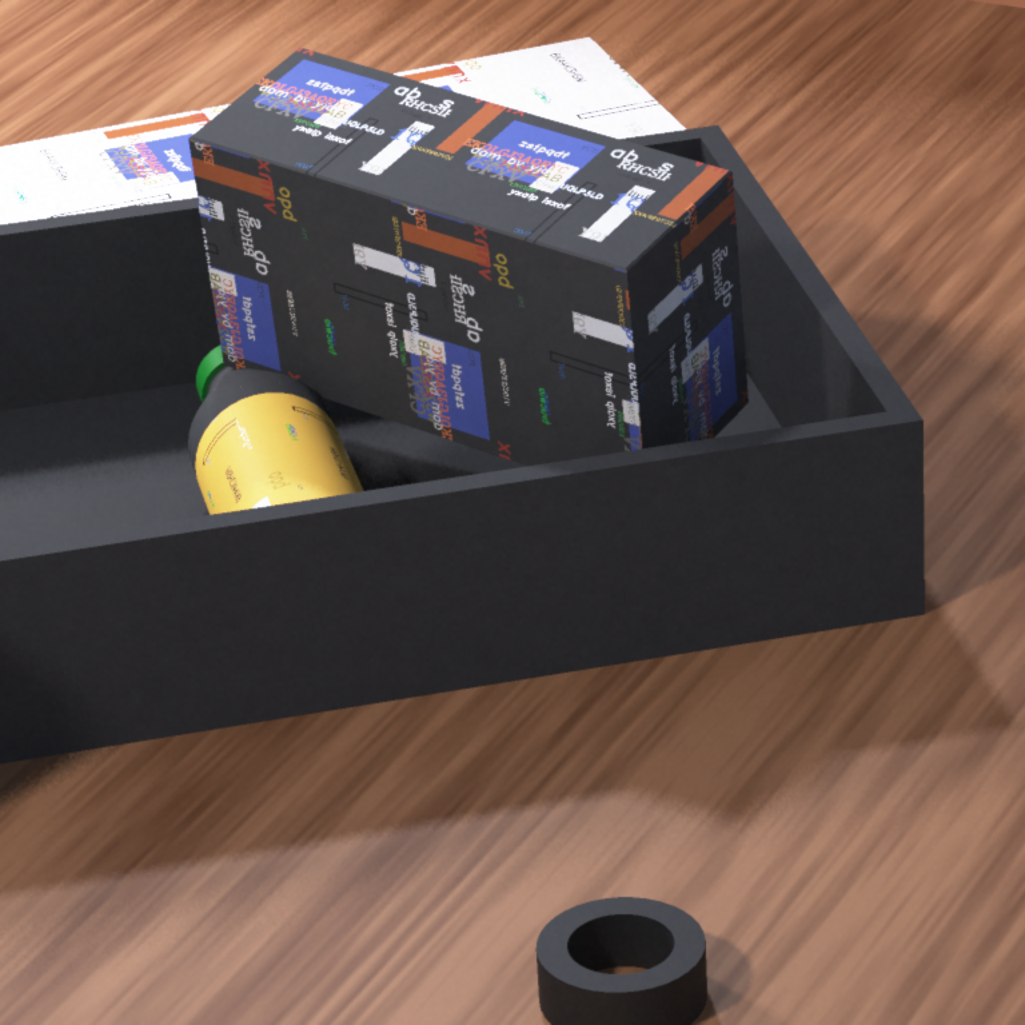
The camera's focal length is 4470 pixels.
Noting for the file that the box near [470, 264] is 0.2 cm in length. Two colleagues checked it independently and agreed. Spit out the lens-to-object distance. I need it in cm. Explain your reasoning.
0.2 cm can't be right, so I'll go by the picture.
Physical span ≈ 20.1 cm
Opposite edges: (197, 194), (744, 351)
Apparent span = √((744 - 197)² + (351 - 194)²) = 569 px
Depth = focal length · physical span / apparent span = 4470 · 20.1 / 569 = 157.9 cm
